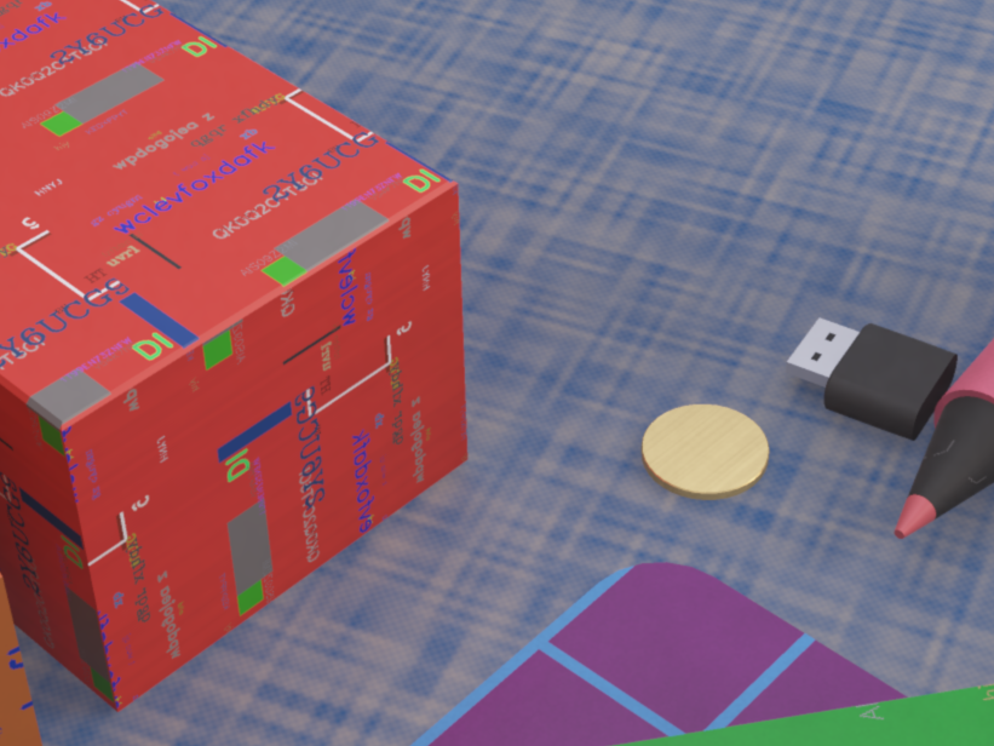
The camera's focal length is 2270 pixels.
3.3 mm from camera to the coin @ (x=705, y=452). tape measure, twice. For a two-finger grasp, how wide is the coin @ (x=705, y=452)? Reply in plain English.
Somewhere near 22 mm.
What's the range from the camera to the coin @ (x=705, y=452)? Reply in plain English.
It looks closer to 400 mm, so I'd double-check that 3.3 mm.
